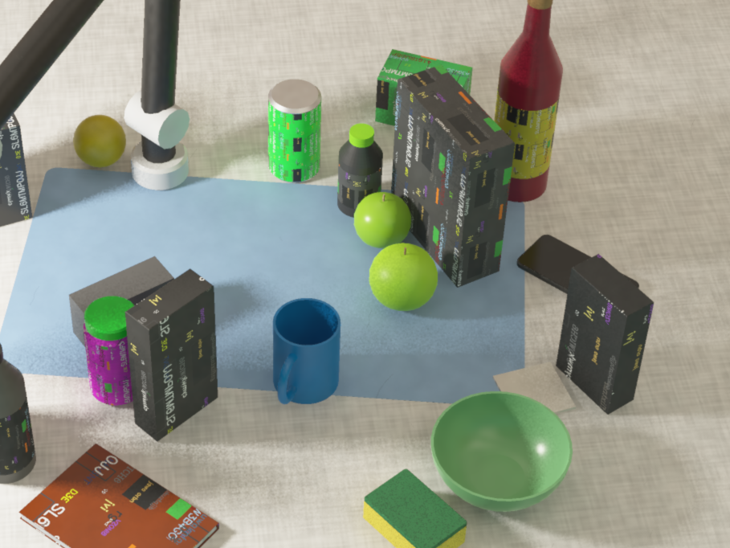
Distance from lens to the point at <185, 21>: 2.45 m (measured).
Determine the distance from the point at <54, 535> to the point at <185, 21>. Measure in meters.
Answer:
Straight-line distance, the point at <54, 535> to the point at <185, 21>: 0.88 m.
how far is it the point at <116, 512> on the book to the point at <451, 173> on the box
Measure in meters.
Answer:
A straight line from the point at <116, 512> on the book to the point at <451, 173> on the box would be 0.53 m long.
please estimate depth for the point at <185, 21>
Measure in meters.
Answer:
Along the camera's viewing axis, the point at <185, 21> is 2.45 m out.
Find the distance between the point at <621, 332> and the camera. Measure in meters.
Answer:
Relative to the camera, the point at <621, 332> sits at a depth of 1.88 m.
